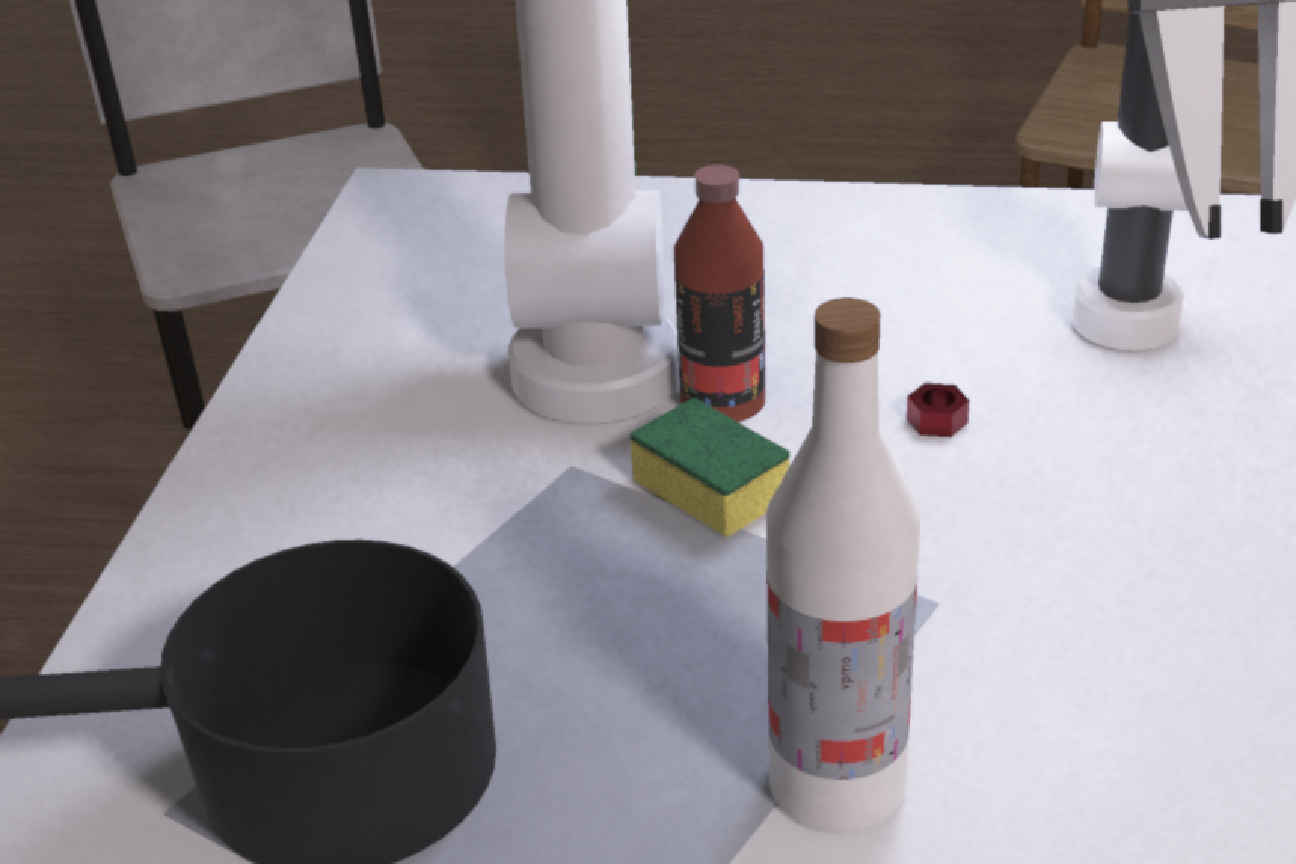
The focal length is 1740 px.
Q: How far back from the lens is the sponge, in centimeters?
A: 114.2
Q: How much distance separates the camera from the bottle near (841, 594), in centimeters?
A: 83.9
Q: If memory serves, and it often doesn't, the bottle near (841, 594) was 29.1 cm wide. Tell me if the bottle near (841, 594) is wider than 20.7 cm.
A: No.
